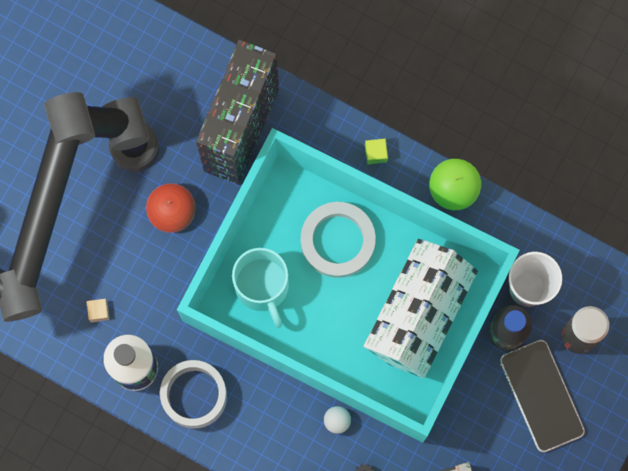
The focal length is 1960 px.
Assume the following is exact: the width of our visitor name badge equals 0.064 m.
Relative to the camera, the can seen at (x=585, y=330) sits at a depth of 2.8 m.
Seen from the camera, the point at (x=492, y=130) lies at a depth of 3.7 m.
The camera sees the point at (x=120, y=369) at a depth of 2.8 m.
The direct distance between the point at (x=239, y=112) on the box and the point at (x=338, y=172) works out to 0.2 m.
